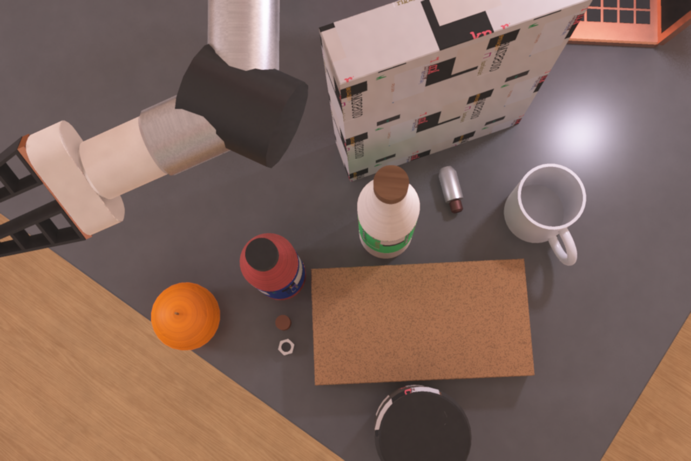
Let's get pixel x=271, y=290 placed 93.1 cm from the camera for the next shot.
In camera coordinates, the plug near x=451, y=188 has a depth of 84.4 cm.
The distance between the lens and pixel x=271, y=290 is 74.9 cm.
